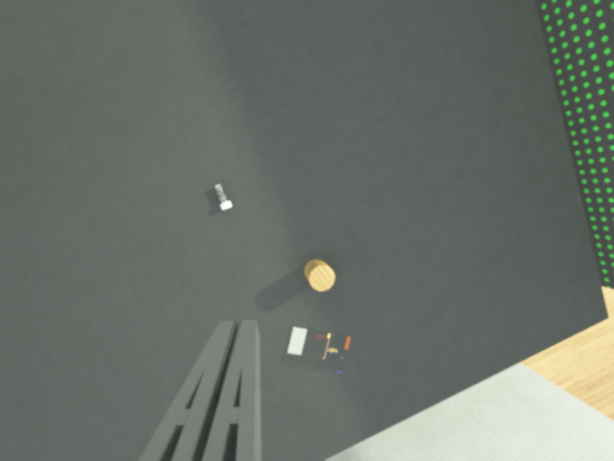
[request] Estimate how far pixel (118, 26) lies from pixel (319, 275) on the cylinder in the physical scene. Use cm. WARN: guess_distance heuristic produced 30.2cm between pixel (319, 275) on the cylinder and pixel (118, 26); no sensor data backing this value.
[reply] 36.2
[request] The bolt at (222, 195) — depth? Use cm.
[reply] 36.1
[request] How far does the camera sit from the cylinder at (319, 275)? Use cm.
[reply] 35.7
